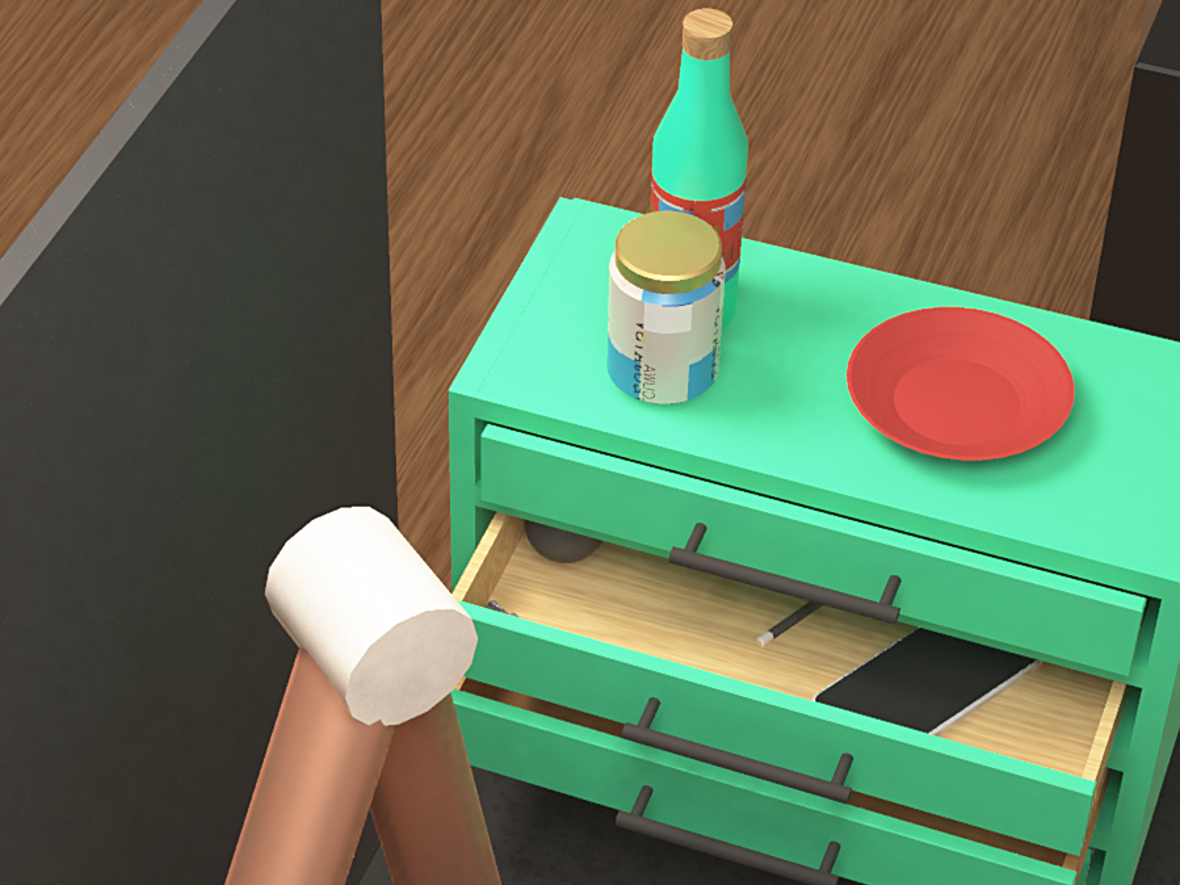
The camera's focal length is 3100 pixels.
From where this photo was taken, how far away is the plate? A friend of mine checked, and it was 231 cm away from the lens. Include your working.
Distance from the camera = 231.0 cm (as stated)
Answer: 231.0 cm
